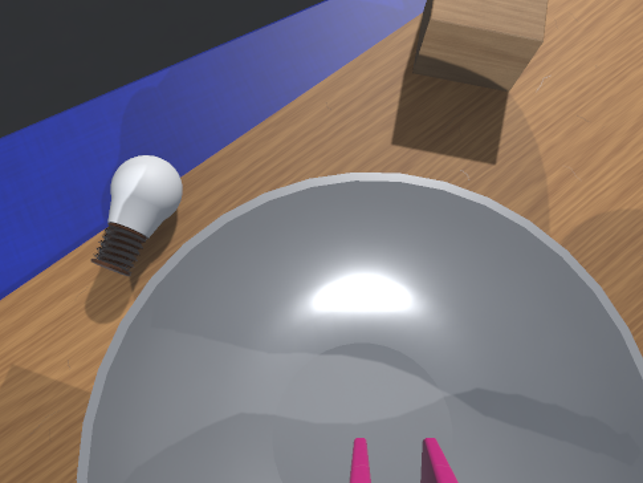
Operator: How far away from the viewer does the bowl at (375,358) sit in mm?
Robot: 246 millimeters.
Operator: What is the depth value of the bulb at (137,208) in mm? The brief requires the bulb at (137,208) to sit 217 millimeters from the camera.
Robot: 237 millimeters.
